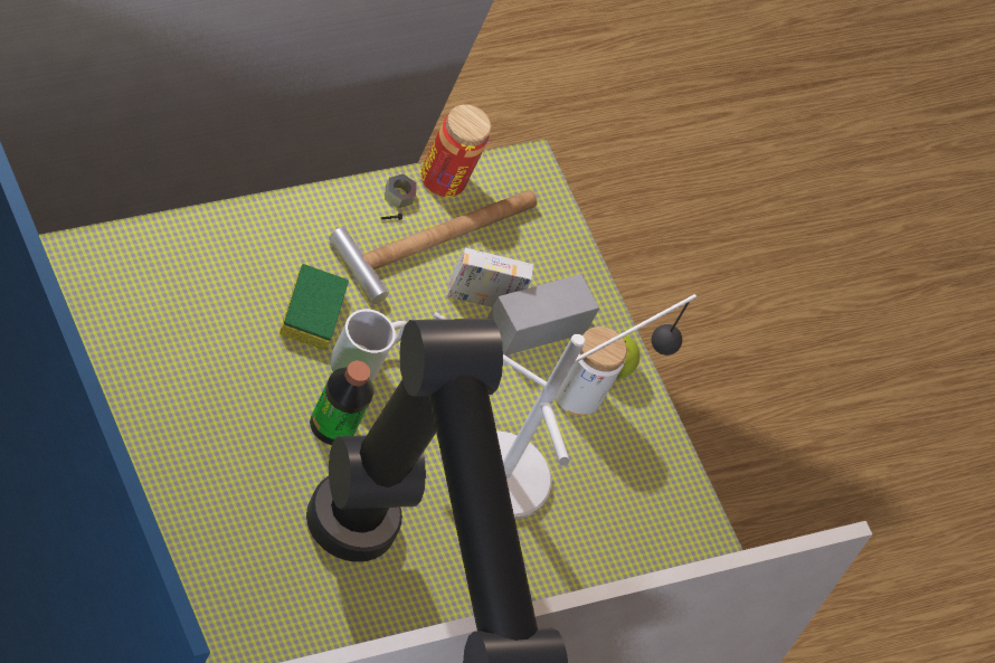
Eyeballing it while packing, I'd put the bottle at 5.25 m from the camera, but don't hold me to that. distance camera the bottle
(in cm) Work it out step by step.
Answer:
True size ≈ 6.1 cm
Edges: (322, 392), (365, 412)
Size in the image = √((365 - 322)² + (412 - 392)²) = 47 px
Focal length ≈ 4120 px
Depth = focal length · true size / size in the image = 4120 · 6.1 / 47 = 534.7 cm
